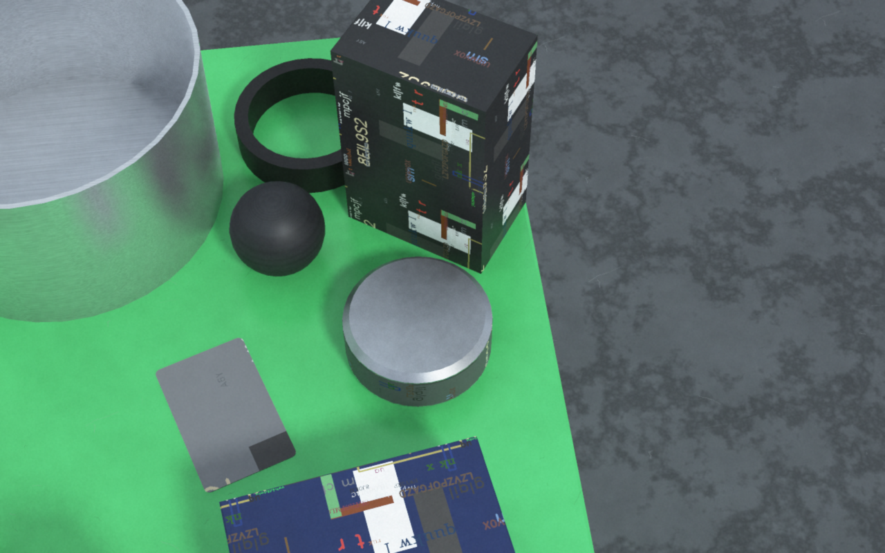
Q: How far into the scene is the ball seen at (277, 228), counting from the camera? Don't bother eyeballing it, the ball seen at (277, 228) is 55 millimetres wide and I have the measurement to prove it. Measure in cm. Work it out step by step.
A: Physical size = 5.5 cm (your figure)
Edges: (229, 228), (324, 228)
Size in pixels = 324 − 229 = 95 px
Focal length ≈ 1340 px
Distance = focal length × physical size / size in pixels = 1340 × 5.5 / 95 = 77.6 cm
